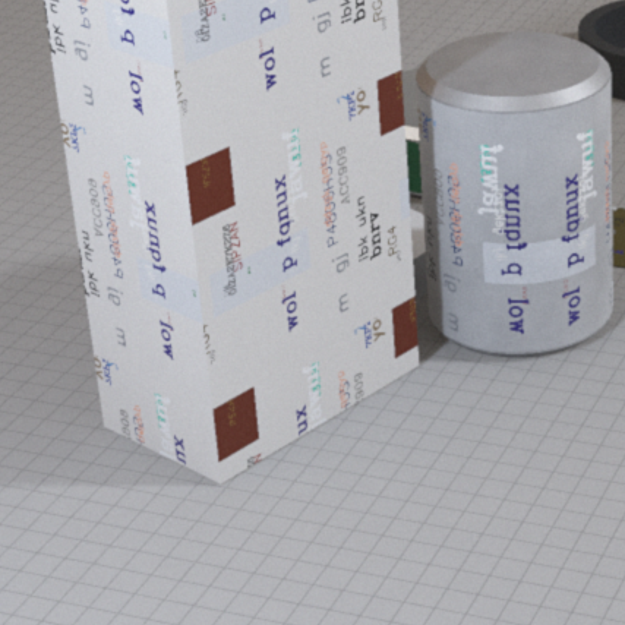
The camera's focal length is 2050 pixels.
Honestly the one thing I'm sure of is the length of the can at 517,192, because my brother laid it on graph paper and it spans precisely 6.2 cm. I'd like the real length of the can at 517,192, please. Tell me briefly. The longest visible dimension of the can at 517,192 is 6.2 cm.
